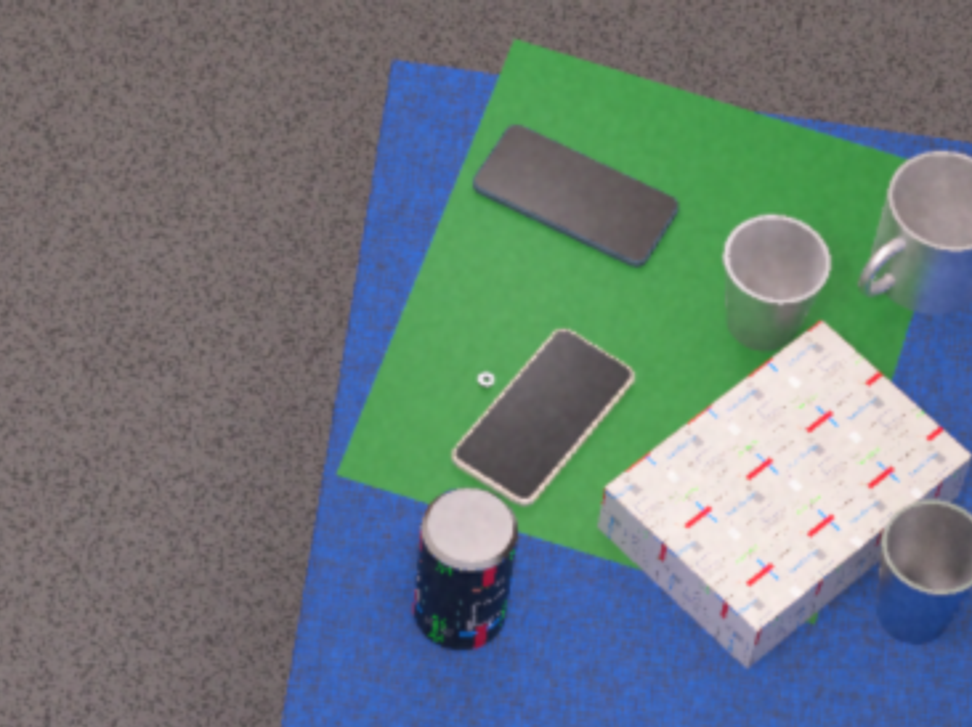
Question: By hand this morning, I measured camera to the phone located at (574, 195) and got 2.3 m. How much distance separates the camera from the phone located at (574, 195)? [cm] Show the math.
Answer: Depth = 230.0 cm (your figure)
There's nothing to calculate: the depth is 230.0 cm.
